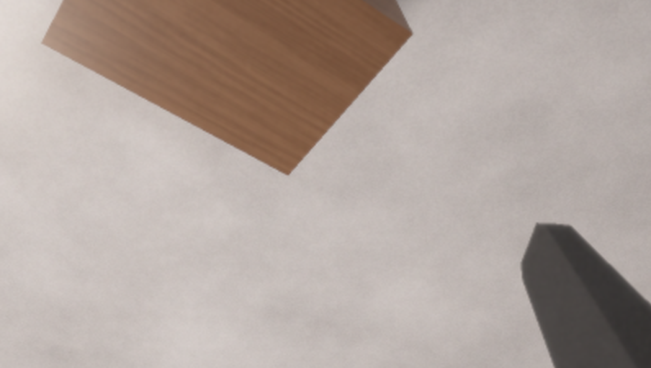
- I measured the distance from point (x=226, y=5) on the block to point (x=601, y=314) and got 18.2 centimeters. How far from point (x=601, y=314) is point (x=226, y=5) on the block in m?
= 0.182
